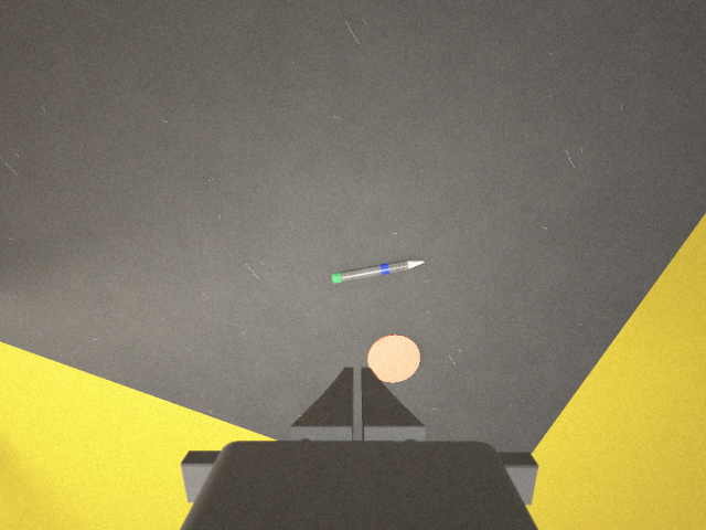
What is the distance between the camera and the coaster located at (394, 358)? 0.469 m.
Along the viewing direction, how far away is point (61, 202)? 0.399 m.
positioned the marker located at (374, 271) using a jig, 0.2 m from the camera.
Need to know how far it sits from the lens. 0.2 m.
